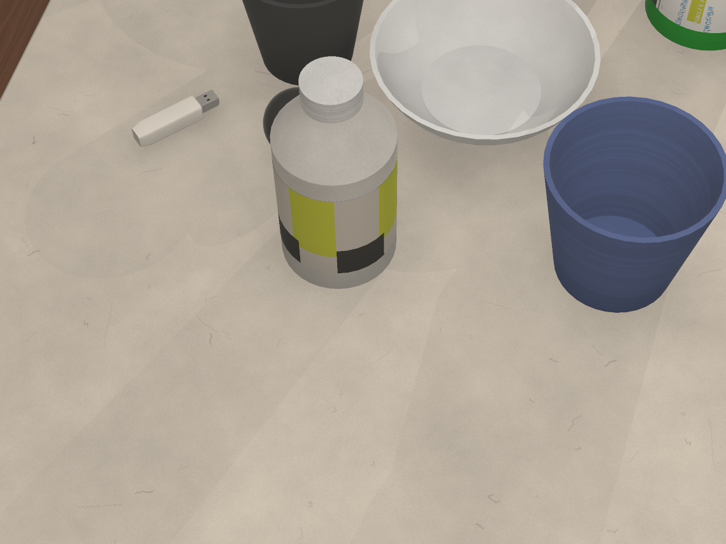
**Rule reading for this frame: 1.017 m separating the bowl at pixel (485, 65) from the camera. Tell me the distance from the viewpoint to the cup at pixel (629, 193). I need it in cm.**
Roughly 92 centimeters.

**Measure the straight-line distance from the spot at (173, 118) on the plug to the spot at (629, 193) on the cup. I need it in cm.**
Roughly 33 centimeters.

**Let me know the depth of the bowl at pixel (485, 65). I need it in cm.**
101.7 centimeters.

